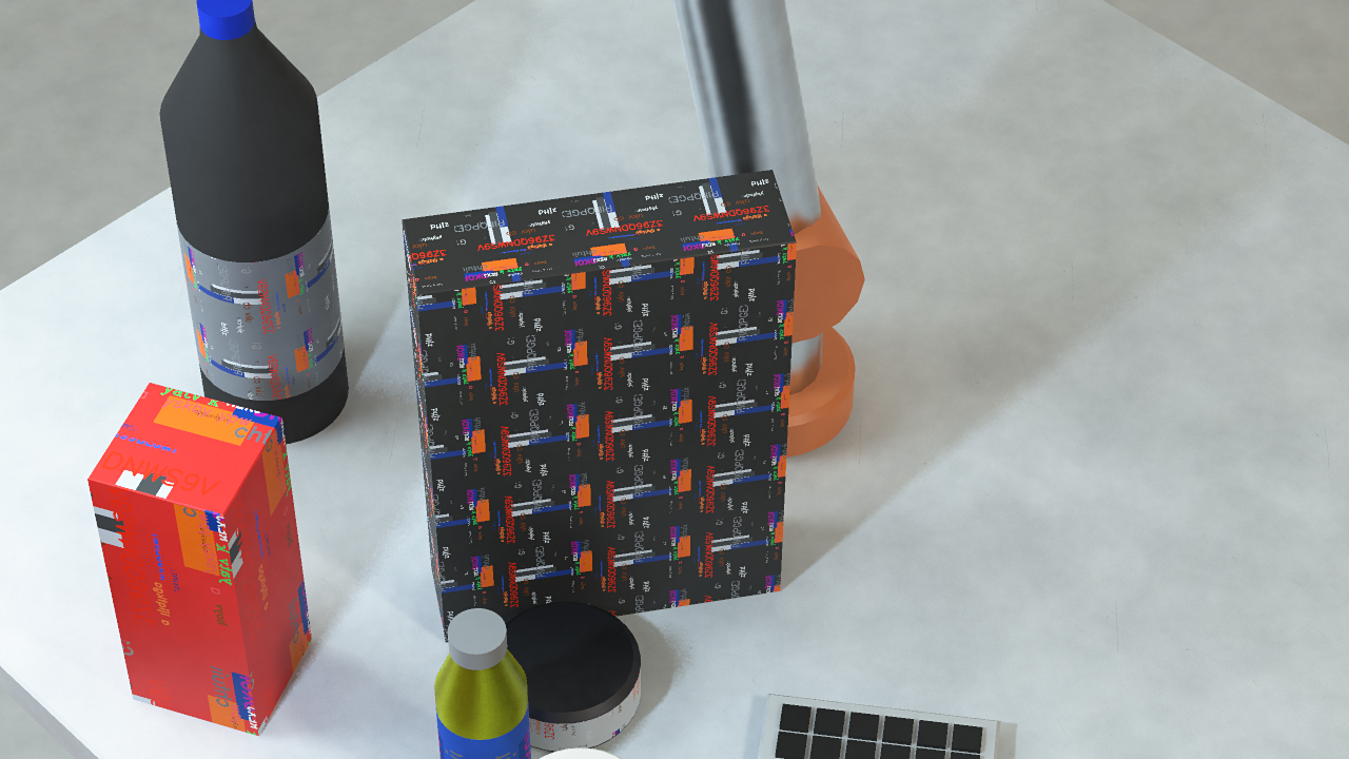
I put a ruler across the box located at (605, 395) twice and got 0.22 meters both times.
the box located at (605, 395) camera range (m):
1.76
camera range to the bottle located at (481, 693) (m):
1.7
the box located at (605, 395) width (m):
0.22
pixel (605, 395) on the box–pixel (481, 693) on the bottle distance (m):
0.19
